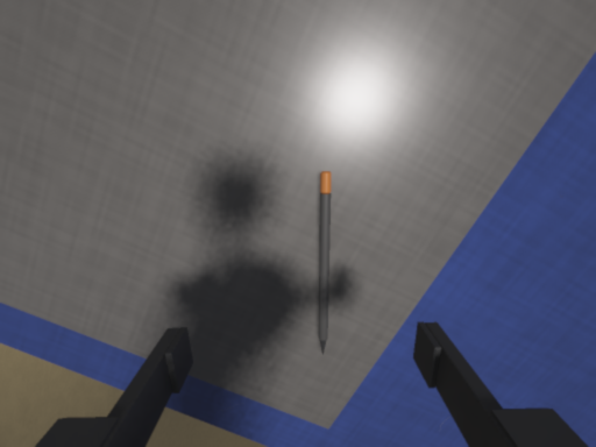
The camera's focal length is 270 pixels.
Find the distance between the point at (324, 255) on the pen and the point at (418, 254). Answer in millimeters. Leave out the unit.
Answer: 68
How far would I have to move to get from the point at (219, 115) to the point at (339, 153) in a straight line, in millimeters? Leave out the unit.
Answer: 78
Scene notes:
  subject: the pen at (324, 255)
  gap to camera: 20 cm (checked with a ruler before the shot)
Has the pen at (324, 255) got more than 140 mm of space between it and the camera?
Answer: yep
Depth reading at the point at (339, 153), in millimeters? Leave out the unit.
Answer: 187
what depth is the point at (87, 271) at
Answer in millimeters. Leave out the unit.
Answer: 214
